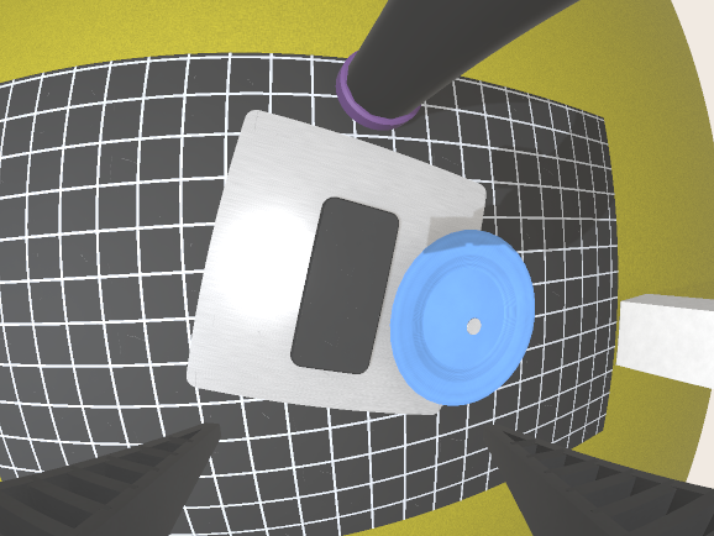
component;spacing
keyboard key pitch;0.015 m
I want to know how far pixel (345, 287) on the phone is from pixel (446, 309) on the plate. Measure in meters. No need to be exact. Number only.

0.12

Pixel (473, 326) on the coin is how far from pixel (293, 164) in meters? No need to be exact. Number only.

0.25

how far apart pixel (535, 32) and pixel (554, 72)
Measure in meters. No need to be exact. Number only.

0.24

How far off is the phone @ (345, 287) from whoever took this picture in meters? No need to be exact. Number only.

0.34

